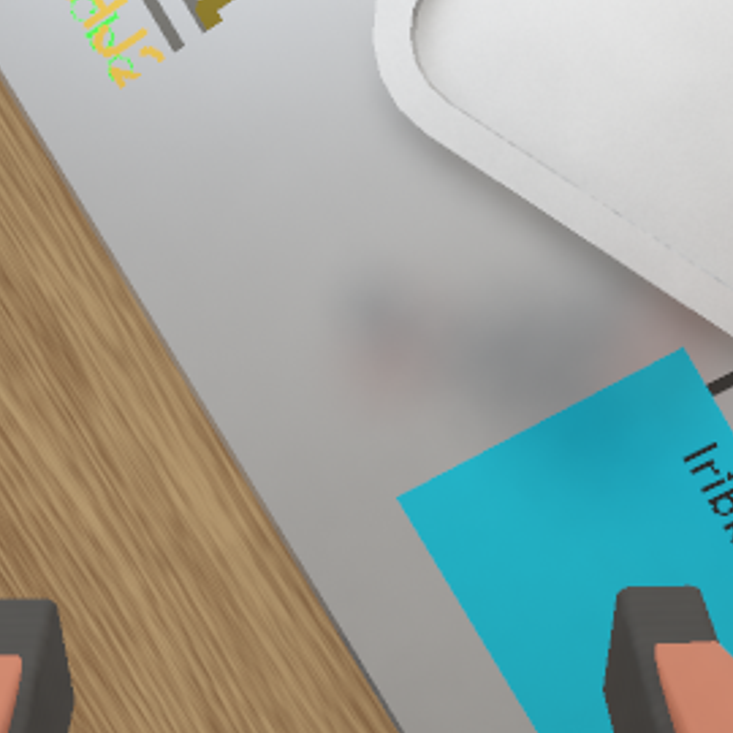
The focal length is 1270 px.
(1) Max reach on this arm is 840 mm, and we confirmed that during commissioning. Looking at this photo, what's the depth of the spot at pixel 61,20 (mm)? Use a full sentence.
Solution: The distance between the lens and the spot at pixel 61,20 is 253 mm.
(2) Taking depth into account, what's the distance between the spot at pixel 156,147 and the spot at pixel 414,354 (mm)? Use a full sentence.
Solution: The segment joining the spot at pixel 156,147 and the spot at pixel 414,354 has a length of 67 mm.
